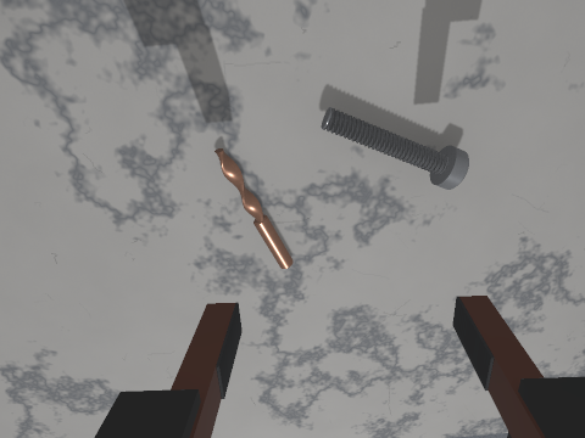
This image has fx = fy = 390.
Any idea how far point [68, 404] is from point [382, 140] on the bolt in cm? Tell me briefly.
approx 30.4cm

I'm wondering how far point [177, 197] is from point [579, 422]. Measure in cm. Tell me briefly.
approx 20.1cm

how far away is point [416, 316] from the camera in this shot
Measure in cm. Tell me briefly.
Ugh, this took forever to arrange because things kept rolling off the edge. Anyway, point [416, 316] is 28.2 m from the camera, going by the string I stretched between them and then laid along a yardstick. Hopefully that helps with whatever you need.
28.2 m can't be right. It looks like about 28.2cm.

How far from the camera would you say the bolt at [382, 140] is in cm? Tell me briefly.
The camera is 19.6cm from the bolt at [382, 140].

